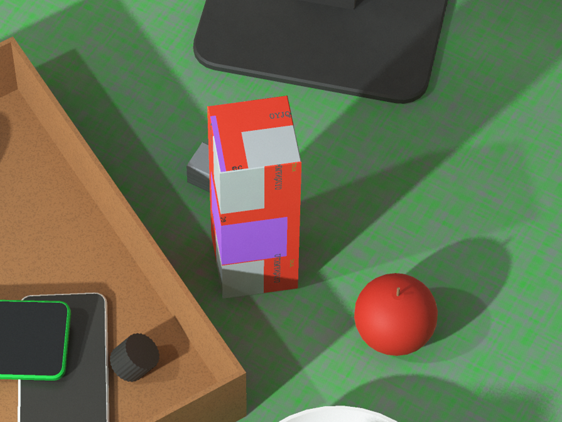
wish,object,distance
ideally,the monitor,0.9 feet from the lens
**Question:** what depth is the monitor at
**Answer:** That's 6.9 feet.

